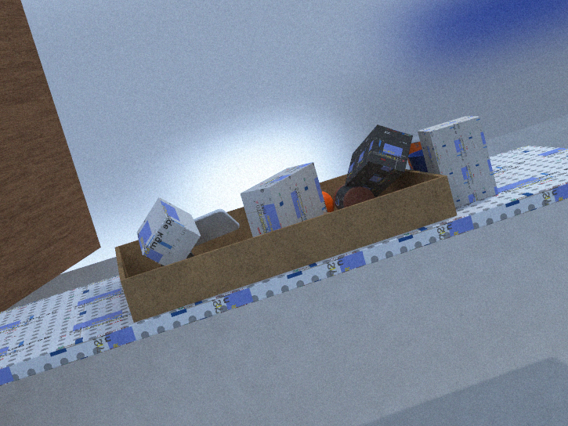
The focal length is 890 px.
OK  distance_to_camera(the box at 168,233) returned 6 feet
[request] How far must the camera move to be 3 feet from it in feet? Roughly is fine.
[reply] It works out to 3 feet.
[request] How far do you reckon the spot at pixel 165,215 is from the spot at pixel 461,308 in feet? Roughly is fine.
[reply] It comes to 7 feet.
